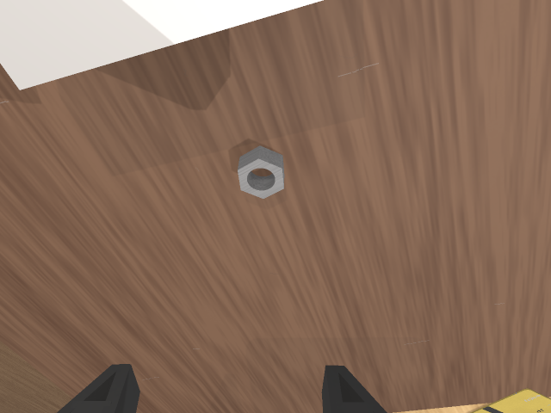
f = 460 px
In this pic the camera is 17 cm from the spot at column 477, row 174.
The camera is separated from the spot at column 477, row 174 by 17 cm.
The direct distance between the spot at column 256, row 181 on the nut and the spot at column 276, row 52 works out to 5 cm.
